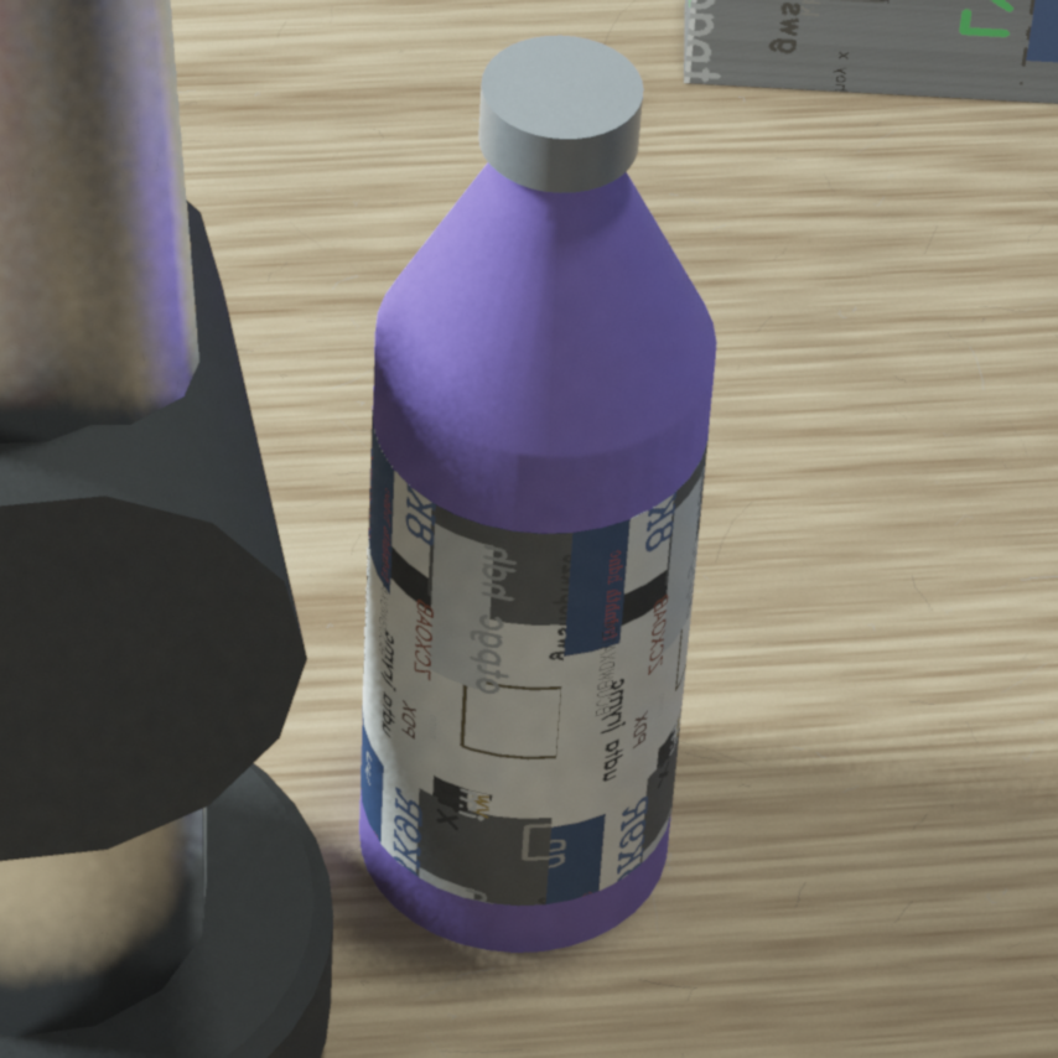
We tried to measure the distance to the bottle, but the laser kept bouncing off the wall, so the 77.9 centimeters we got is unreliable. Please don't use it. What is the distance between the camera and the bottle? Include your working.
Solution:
True span ~ 6.5 cm
Endpoints: (369, 478), (700, 508)
Span in the image = sqrt((700 - 369)**2 + (508 - 478)**2) = 332 px
Focal length ~ 4870 px
Depth = focal length * true span / span in the image = 4870 * 6.5 / 332 = 95.3 cm
